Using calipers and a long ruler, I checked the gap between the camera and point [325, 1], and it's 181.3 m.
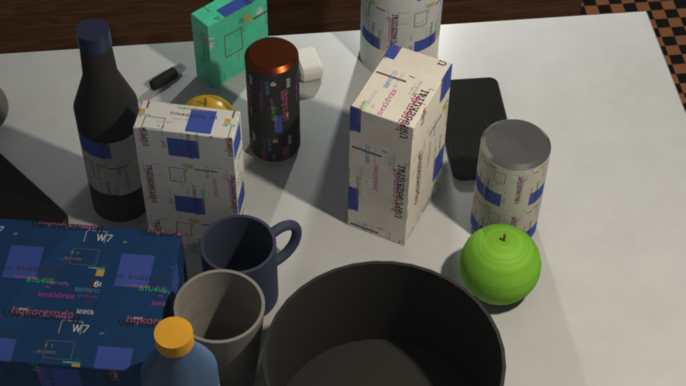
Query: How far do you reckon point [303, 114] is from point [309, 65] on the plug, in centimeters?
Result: approx. 5.9 centimeters
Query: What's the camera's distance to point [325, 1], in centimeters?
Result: I think there's been a mix-up: it looks like 181.3 centimeters, not 181.3 m.
